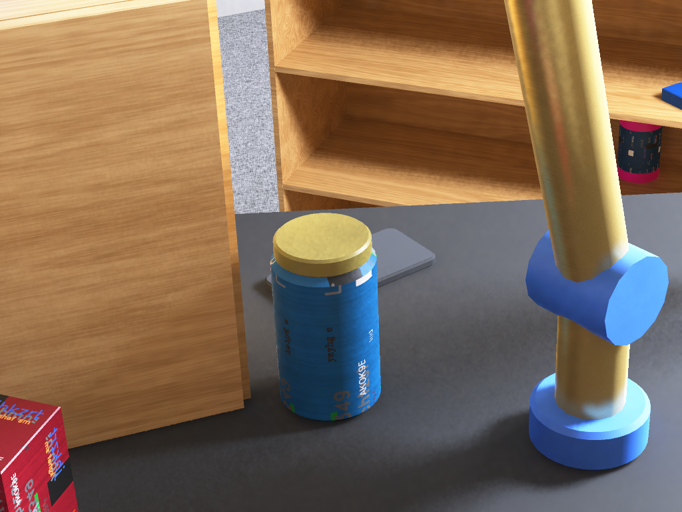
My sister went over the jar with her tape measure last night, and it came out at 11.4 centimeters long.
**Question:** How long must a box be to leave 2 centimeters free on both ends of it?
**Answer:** 15.4 centimeters

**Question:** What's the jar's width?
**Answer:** 5.6 centimeters

